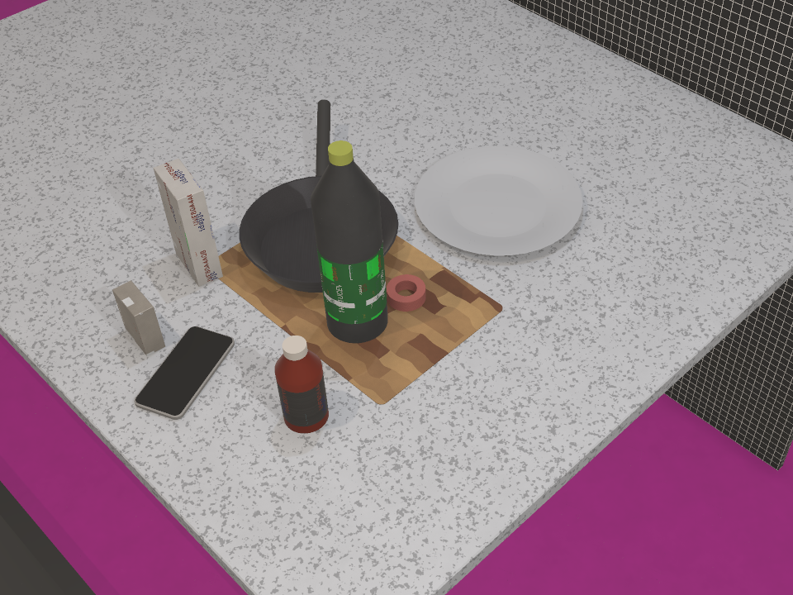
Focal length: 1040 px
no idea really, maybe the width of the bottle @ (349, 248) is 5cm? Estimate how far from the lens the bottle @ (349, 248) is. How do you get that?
Real span ≈ 8.6 cm
Edges: (316, 244), (382, 239)
Span in pixels = √((382 - 316)² + (244 - 239)²) = 66 px
Distance from the camera = focal length · real span / span in pixels = 1040 · 8.6 / 66 = 135.5 cm
